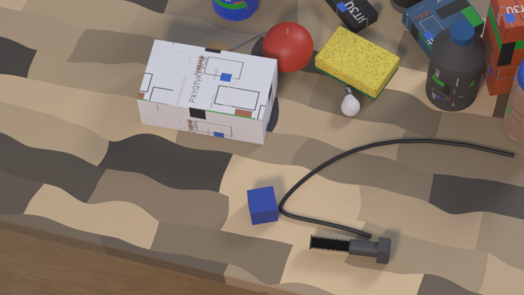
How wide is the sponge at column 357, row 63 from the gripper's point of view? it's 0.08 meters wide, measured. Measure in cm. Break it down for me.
True span ≈ 8.0 cm, as given
There's nothing to calculate: the width is 8.0 cm.
